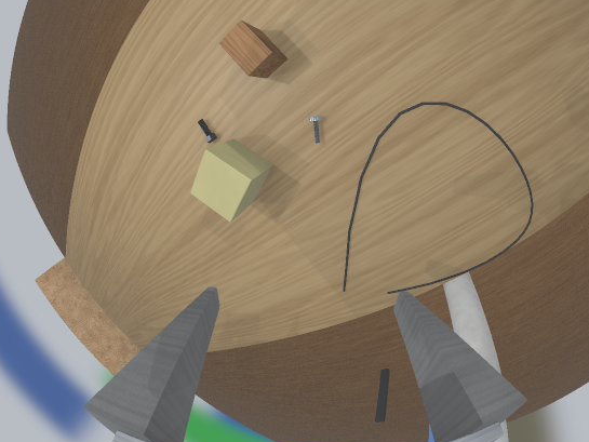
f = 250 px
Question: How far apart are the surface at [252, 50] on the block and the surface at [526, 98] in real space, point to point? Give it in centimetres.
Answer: About 27.7 centimetres

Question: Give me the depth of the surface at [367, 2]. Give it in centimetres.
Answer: About 16.2 centimetres

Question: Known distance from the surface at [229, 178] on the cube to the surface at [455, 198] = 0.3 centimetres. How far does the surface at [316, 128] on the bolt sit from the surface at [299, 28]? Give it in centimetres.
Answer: About 10.7 centimetres

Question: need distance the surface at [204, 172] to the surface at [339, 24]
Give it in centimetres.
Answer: About 20 centimetres

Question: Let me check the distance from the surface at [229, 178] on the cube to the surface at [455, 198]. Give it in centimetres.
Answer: About 23.4 centimetres, going by the photo. Is 0.3 centimetres a typo?

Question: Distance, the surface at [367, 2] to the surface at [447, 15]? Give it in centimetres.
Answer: About 7.9 centimetres

